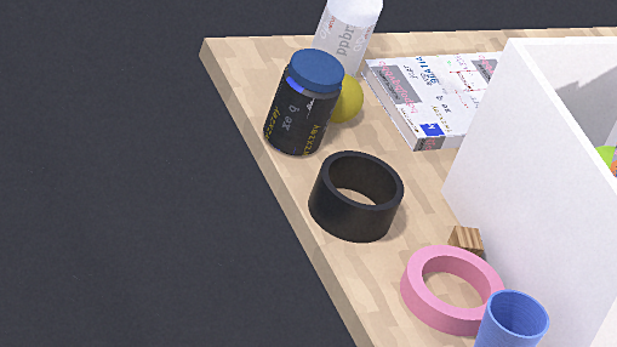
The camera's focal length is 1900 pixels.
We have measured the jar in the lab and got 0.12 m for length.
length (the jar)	0.12 m
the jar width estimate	0.06 m
